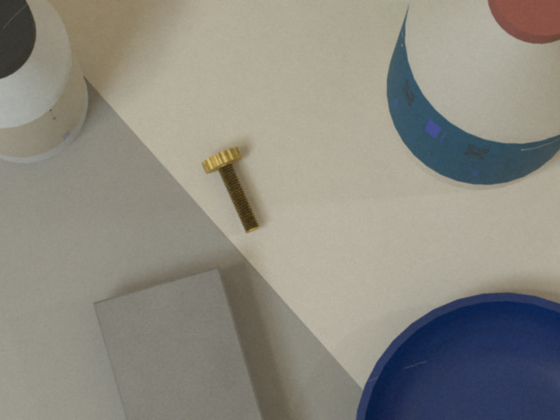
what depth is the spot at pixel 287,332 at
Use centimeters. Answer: Close to 89.4 cm.
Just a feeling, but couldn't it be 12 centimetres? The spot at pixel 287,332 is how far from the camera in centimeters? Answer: Estimated at 89.4 cm.
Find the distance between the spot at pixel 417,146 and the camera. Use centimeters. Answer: Depth: 86.4 cm.
